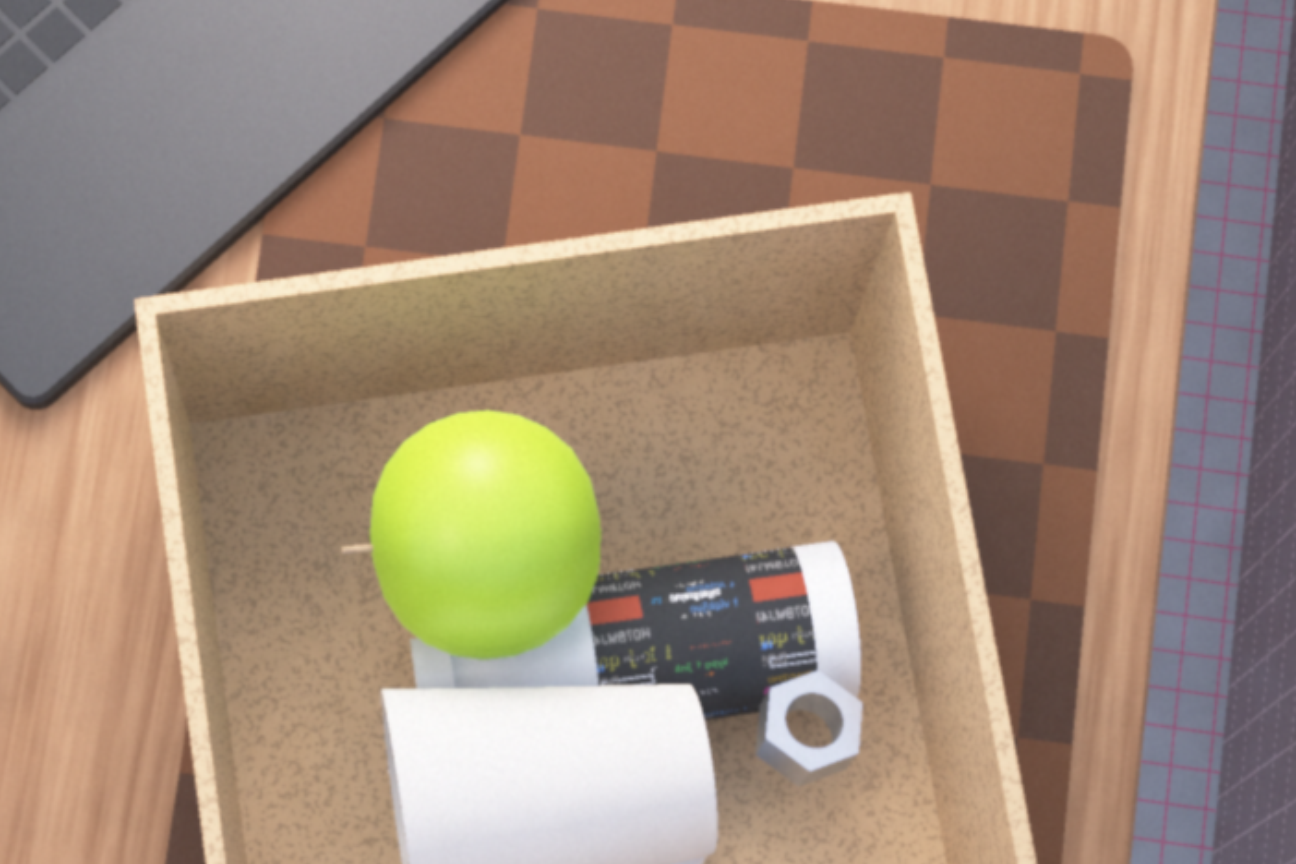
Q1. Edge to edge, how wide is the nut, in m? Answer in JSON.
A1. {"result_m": 0.037}

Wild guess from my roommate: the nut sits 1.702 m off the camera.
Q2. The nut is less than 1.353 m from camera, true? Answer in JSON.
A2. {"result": true}

